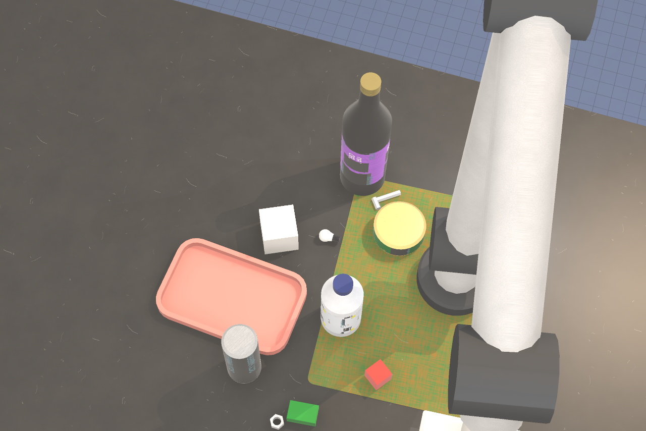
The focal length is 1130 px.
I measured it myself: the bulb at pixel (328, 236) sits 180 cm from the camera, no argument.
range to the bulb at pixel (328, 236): 180 cm
